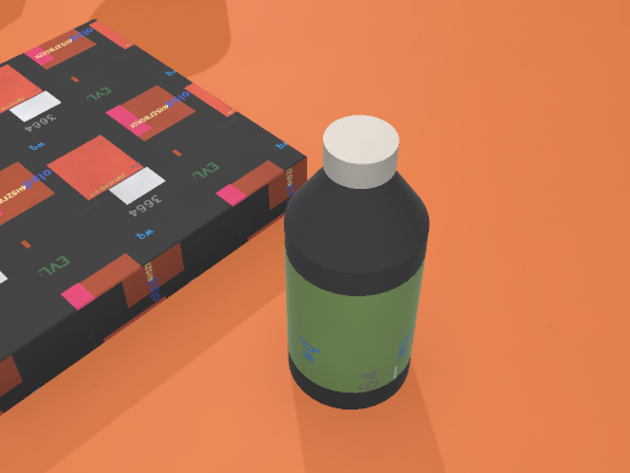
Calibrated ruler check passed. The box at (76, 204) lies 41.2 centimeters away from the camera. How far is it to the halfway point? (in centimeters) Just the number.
20.6
